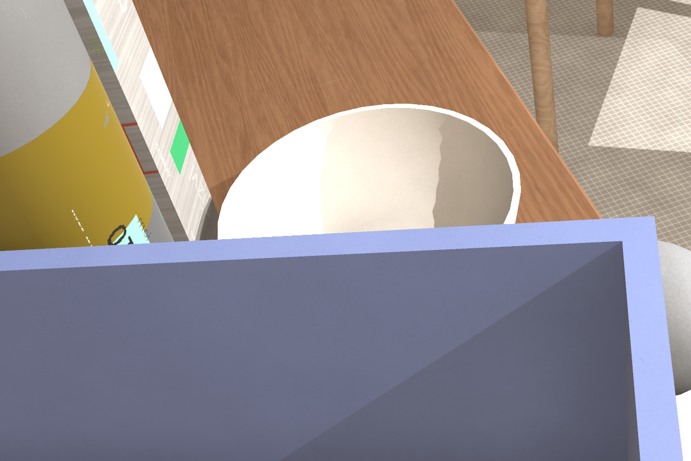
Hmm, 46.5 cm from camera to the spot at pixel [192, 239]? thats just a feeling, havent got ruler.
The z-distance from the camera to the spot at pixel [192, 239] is 42.9 cm.
